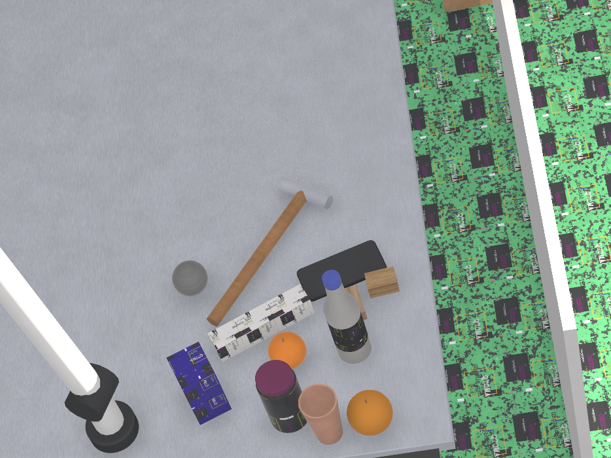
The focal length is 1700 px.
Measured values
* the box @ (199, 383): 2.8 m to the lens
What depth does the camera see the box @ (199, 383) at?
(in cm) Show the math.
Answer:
Depth: about 280.0 cm (from the question)
Answer: 280.0 cm
